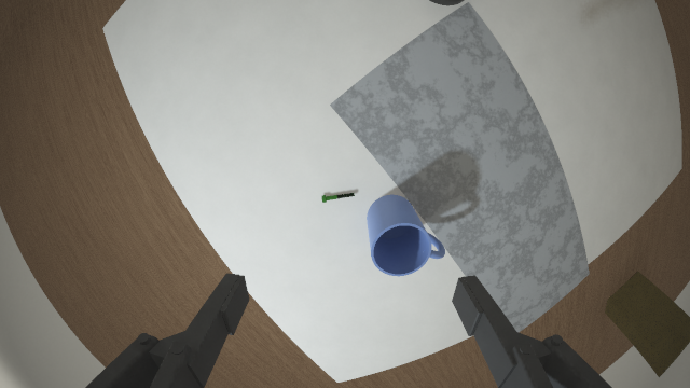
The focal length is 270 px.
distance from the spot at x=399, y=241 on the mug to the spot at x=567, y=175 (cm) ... 32.8
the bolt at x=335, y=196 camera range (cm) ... 36.6
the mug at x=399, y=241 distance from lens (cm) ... 37.3
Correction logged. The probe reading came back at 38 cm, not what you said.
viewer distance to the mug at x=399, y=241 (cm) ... 38
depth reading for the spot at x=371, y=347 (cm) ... 48.5
